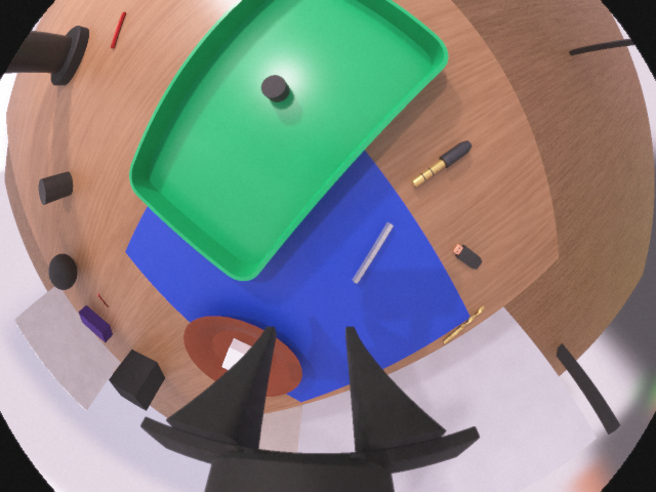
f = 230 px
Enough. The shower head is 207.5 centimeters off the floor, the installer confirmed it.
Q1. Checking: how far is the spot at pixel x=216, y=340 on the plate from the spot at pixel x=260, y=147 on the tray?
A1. About 20.8 centimeters, straight-line.

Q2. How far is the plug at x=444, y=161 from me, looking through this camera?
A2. It's about 14.3 centimeters away.

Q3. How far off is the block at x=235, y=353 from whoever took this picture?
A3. 20.5 centimeters from the camera.

